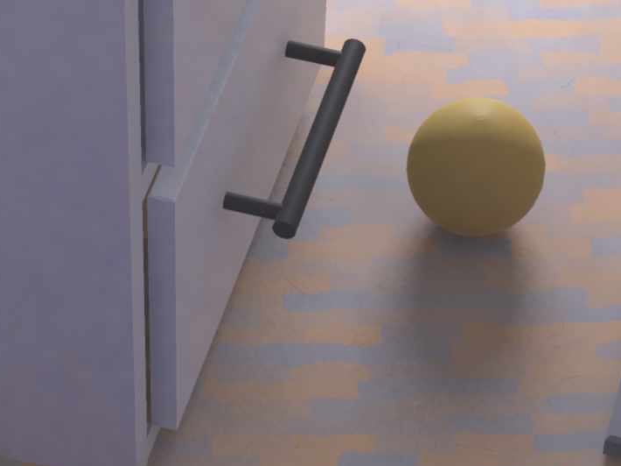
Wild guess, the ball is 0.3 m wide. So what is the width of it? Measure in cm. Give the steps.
Depth ≈ 135.3 cm
Opposite edges: (414, 136), (537, 197)
Apparent span = √((537 − 414)² + (197 − 136)²) = 137 px
Focal length ≈ 2850 px
Real span = depth × apparent span ÷ focal length = 135.3 × 137 ÷ 2850 = 6.5 cm
